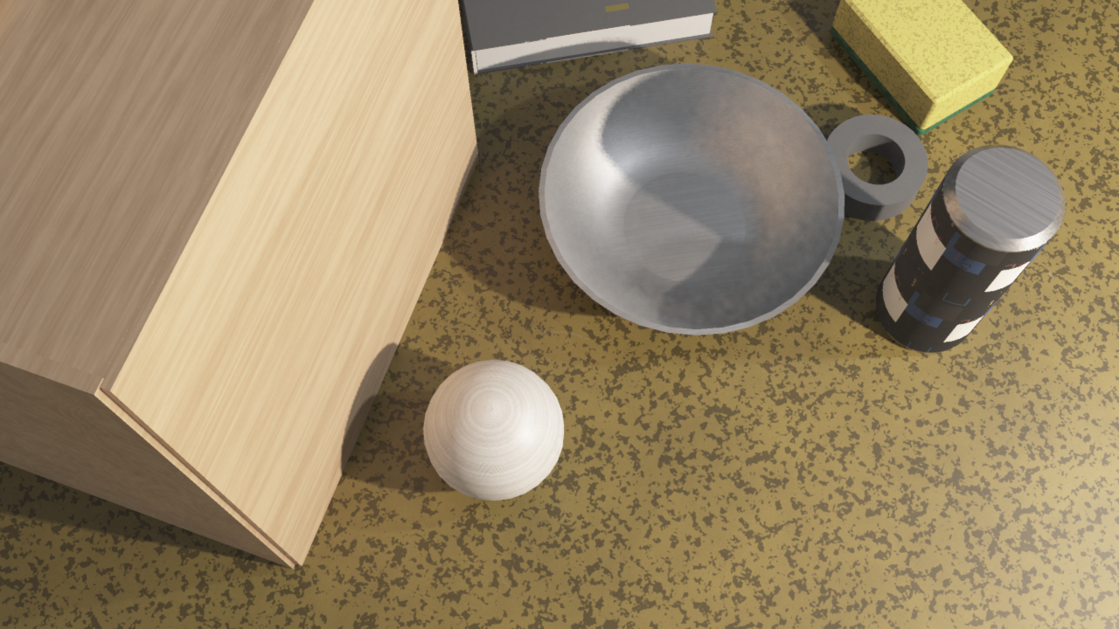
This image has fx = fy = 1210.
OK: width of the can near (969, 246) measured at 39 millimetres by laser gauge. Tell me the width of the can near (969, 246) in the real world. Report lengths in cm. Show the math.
Actual span = 3.9 cm (given)
So the width is 3.9 cm.
